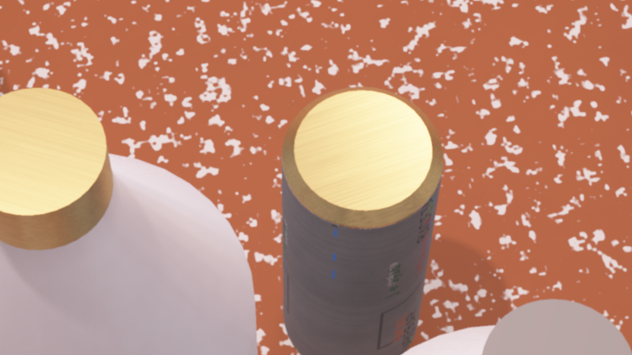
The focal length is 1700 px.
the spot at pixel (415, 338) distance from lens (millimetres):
667
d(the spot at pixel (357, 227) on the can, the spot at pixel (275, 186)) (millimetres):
157
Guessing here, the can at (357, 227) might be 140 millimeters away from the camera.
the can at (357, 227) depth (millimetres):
545
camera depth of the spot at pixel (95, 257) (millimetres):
366
